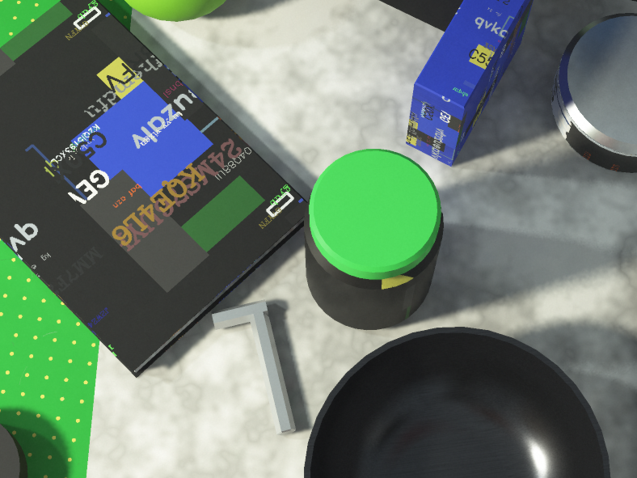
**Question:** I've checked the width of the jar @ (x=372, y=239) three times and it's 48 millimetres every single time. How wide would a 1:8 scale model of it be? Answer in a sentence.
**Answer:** That comes to 6 millimetres.

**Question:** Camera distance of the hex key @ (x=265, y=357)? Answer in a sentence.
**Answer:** Along the camera's viewing axis, the hex key @ (x=265, y=357) is 523 millimetres out.

